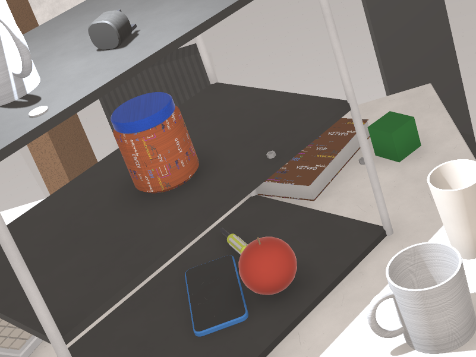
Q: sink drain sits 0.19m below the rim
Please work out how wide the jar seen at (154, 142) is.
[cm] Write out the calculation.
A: Depth ≈ 110.4 cm
Edges: (122, 155), (186, 130)
Apparent size = √((186 - 122)² + (155 - 130)²) = 69 px
Focal length ≈ 930 px
Actual size = depth × apparent size / focal length = 110.4 × 69 / 930 = 8.2 cm
